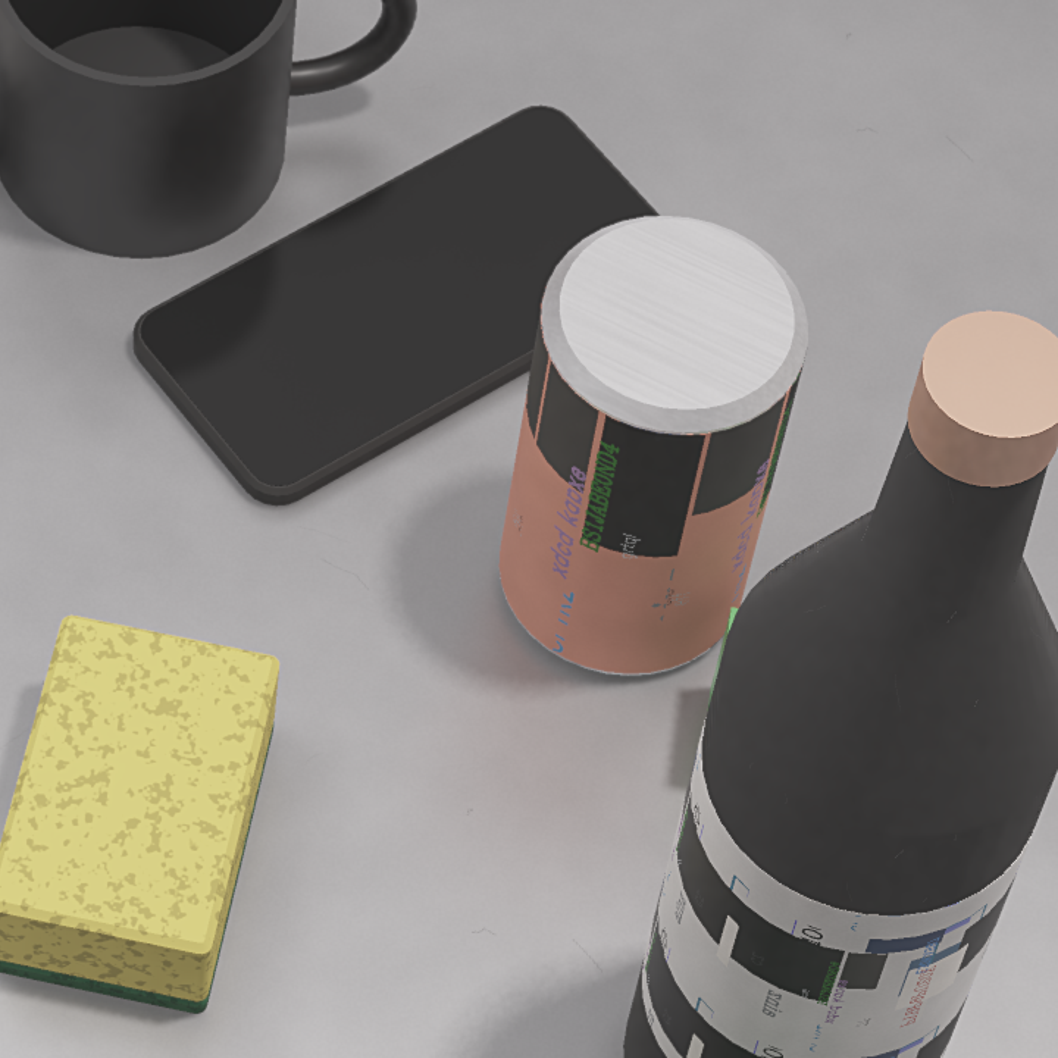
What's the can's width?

6.4 cm.

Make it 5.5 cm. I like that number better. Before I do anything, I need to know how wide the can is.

6.4 cm.

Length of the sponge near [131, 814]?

9.4 cm.

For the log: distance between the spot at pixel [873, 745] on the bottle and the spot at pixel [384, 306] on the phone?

33.3 cm.

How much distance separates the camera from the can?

105.2 cm.

